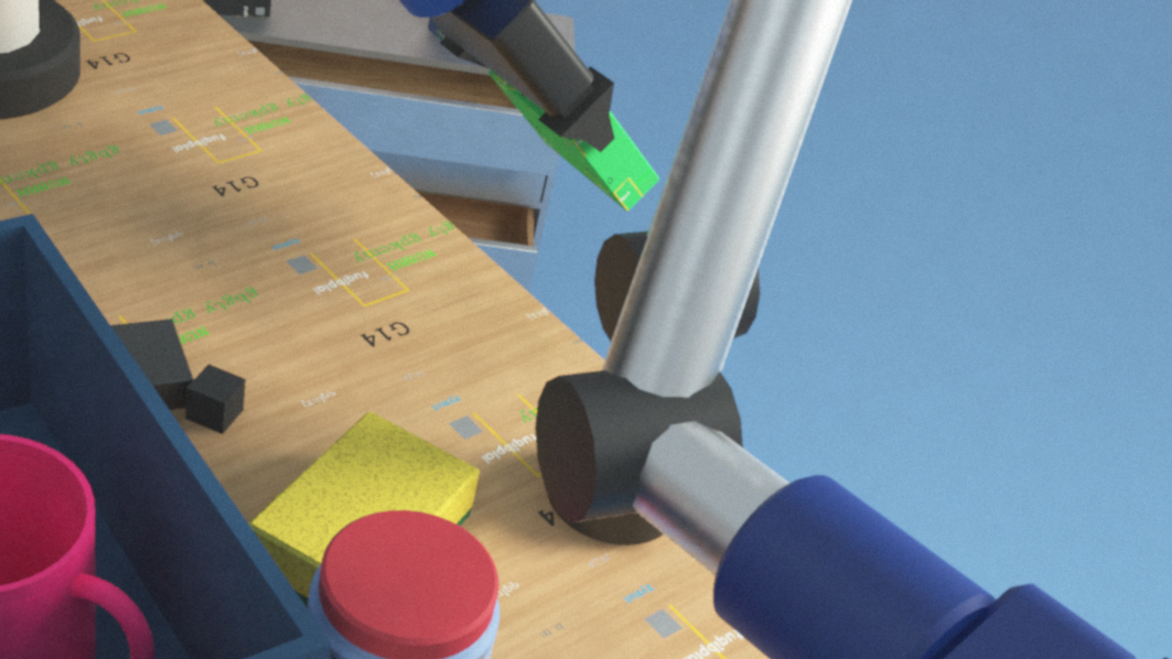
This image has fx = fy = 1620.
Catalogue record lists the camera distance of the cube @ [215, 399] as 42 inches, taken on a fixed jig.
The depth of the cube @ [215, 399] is 42 inches.
